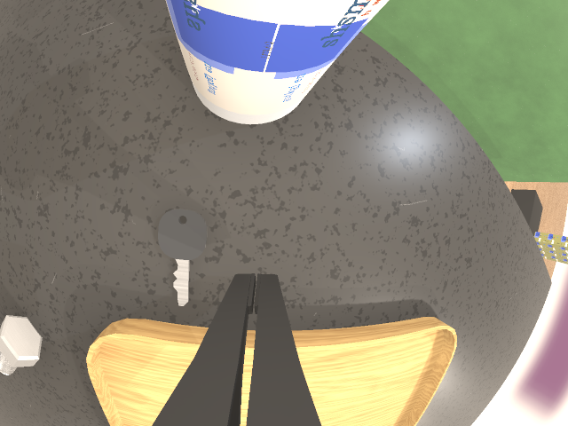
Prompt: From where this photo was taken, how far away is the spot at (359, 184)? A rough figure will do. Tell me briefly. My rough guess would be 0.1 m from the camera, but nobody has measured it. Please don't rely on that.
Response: Close to 0.12 m.

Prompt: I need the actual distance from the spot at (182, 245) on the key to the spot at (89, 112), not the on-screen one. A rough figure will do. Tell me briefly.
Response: Approximately 0.09 m.

